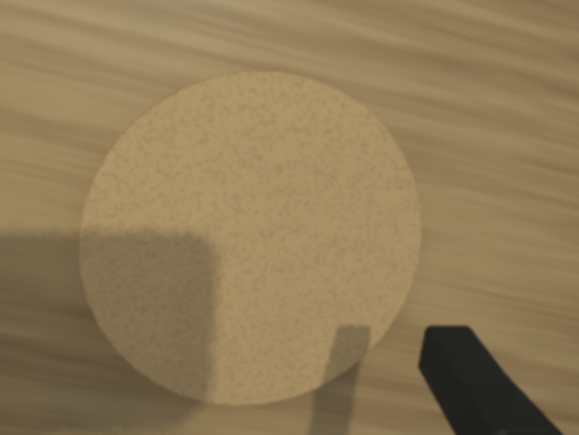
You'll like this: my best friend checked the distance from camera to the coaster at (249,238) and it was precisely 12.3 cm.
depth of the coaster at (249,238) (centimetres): 12.3
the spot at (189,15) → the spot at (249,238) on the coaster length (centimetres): 4.4
